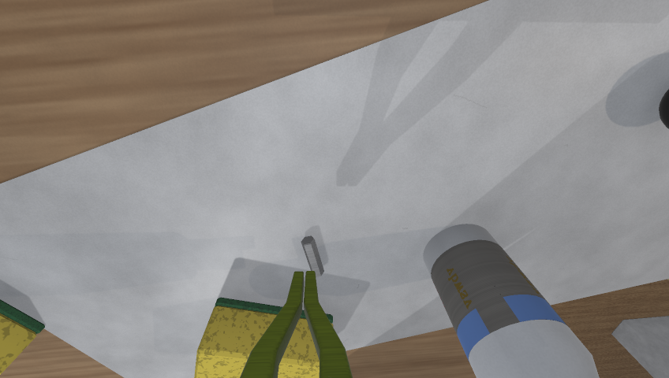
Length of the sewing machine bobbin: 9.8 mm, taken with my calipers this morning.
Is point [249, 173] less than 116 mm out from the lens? no
